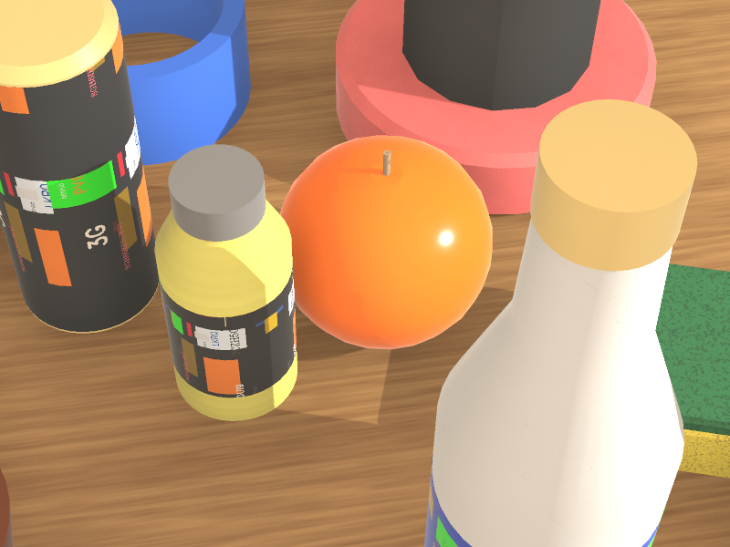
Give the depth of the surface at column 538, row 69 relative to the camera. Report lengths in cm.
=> 53.7
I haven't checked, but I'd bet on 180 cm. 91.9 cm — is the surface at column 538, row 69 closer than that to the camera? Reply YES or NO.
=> YES
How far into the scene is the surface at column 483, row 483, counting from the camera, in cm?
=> 31.9
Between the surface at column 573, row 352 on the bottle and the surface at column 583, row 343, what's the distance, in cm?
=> 0.4
